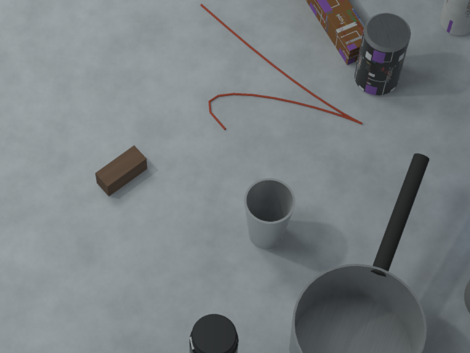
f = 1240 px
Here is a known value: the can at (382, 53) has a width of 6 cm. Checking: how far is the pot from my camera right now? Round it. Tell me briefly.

The depth of the pot is 156 cm.

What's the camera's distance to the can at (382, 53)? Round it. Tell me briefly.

In camera coordinates, the can at (382, 53) has a depth of 161 cm.

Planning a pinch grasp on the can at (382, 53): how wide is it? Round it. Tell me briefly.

The span of the can at (382, 53) from edge to edge is 6 cm.

